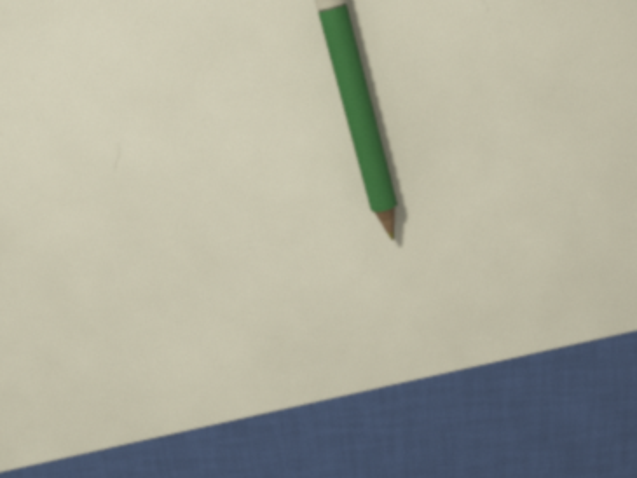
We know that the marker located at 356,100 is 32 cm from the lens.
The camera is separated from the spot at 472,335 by 36 cm.
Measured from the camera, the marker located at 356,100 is 32 cm away.
